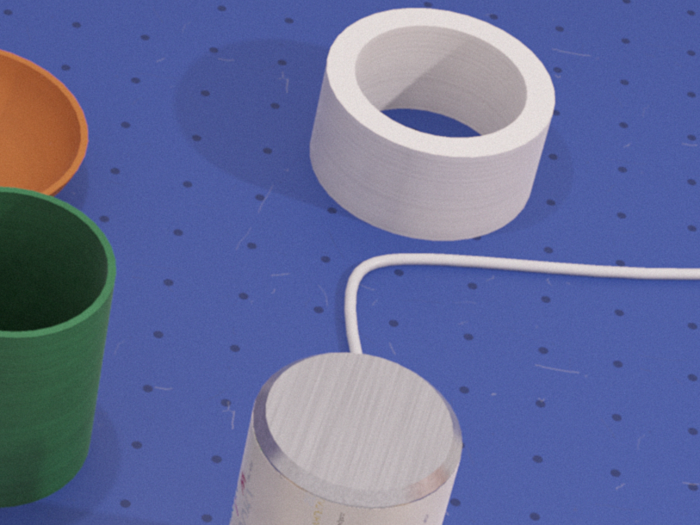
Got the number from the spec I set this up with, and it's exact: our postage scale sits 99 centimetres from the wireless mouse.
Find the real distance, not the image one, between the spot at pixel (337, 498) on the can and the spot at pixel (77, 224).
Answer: About 17.3 centimetres, straight-line.
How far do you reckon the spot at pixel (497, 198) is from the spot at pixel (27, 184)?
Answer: Straight line: 20.1 centimetres.
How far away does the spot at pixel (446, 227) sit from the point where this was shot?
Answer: Looks like 124.5 centimetres.
